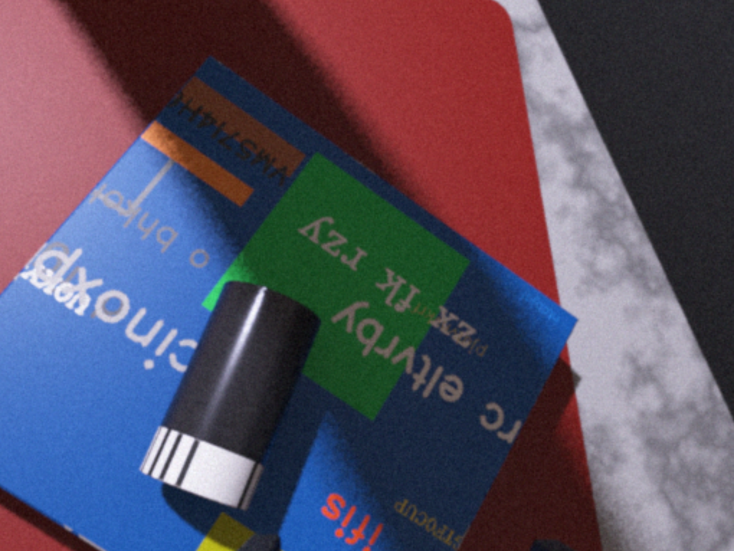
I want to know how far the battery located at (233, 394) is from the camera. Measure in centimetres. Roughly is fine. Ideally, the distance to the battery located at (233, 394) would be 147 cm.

20

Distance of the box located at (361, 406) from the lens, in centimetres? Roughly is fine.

24

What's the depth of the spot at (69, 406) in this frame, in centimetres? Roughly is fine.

22

